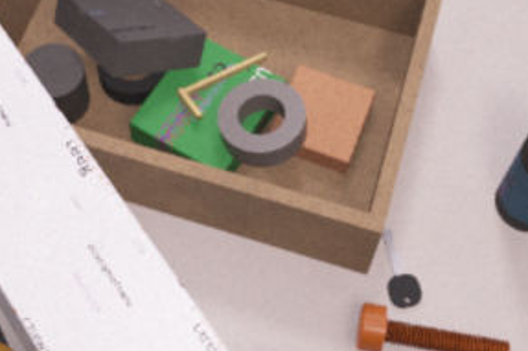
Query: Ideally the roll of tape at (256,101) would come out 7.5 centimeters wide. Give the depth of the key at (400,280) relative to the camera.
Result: 69.6 centimeters
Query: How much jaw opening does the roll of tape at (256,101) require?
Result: 5.7 centimeters
